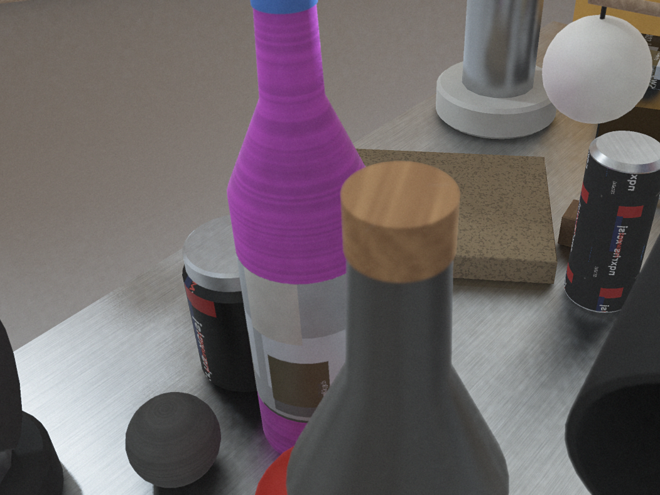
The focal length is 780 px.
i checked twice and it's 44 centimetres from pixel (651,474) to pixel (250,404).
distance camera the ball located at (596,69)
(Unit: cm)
48.8
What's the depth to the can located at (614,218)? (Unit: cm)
67.4
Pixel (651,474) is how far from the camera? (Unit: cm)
28.6
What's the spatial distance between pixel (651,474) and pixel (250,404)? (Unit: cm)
44
